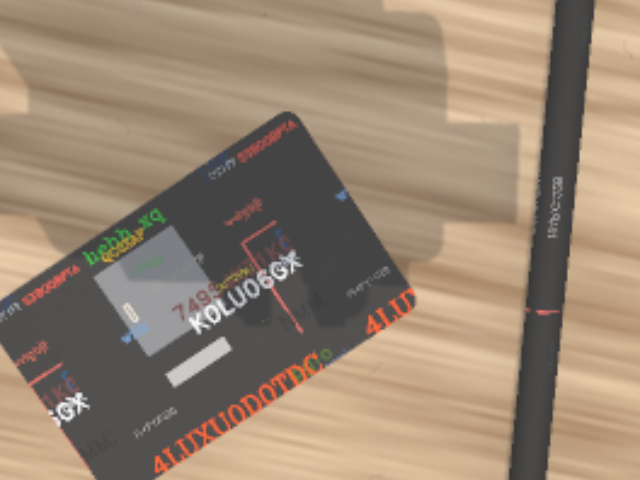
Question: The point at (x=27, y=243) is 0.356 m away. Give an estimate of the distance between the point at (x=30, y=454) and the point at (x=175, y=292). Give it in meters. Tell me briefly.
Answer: I get 0.071 m.

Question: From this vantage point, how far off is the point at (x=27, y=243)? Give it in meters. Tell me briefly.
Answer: From what you told me, 0.356 m.

